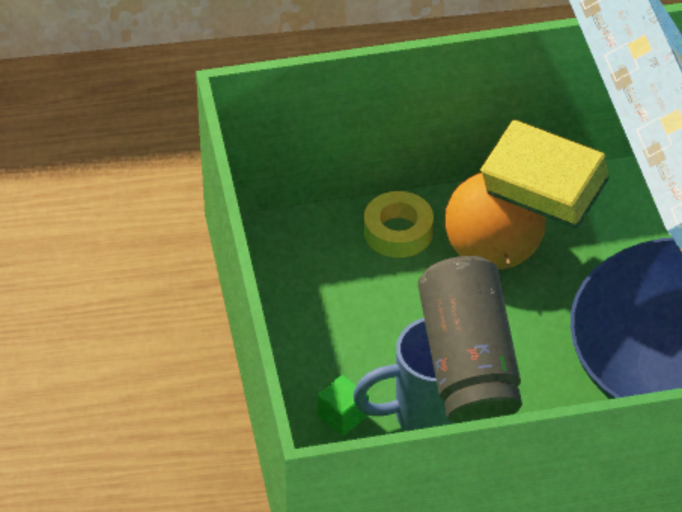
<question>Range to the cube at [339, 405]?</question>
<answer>2.34 m.</answer>
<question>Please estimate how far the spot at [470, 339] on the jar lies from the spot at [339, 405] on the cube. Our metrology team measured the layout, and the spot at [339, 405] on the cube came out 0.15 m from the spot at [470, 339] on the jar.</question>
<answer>0.15 m.</answer>
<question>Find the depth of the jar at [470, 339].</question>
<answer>2.25 m.</answer>
